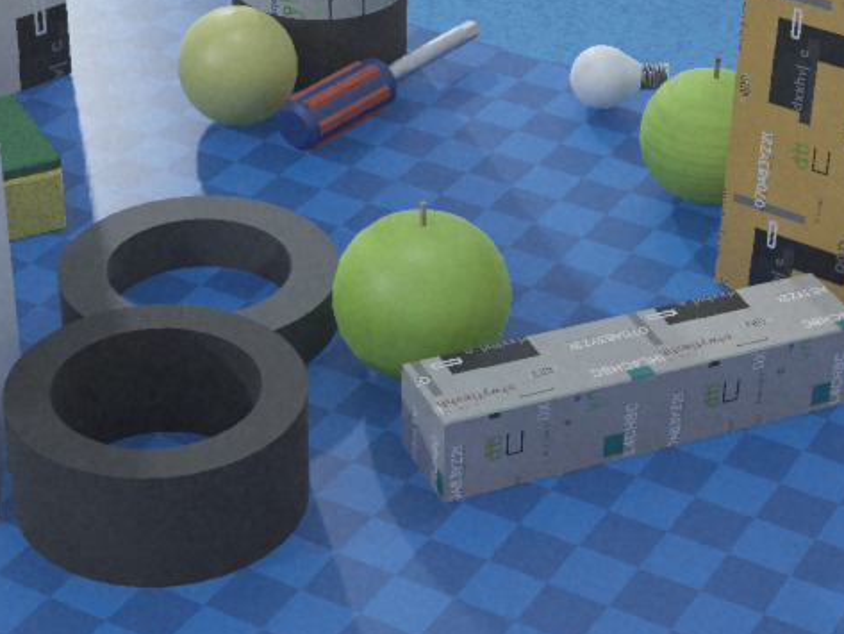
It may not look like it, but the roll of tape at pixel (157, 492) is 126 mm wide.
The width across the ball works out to 67 mm.
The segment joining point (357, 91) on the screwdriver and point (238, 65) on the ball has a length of 72 mm.
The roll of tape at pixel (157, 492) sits 905 mm from the camera.
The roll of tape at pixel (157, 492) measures 126 mm across.
